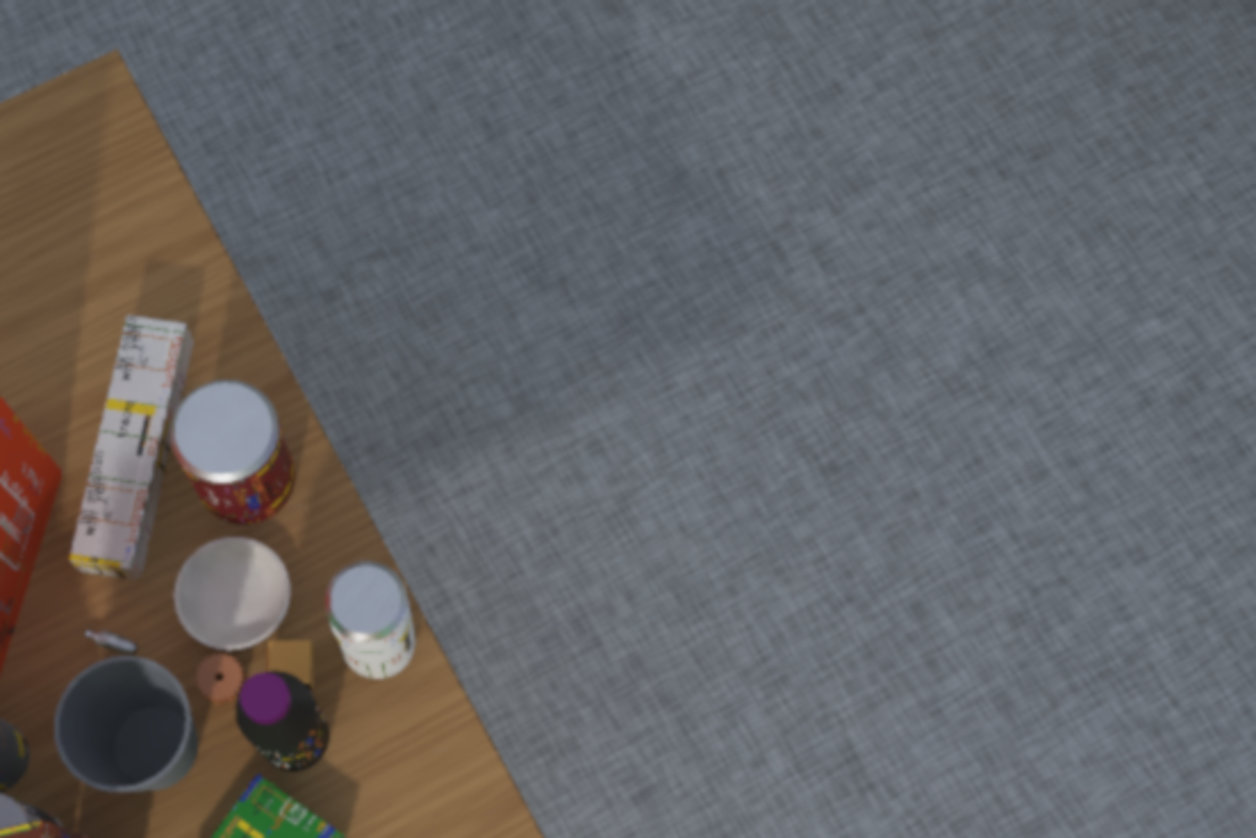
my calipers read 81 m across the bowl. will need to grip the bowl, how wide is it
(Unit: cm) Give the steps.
81 m can't be right, so I'll go by the picture.
Depth: about 111.3 cm
Edge pixels: (176, 593), (287, 593)
Apparent span = 287 - 176 = 111 px
Focal length: about 1530 px
Physical span = depth * apparent span / focal length = 111.3 * 111 / 1530 = 8.1 cm
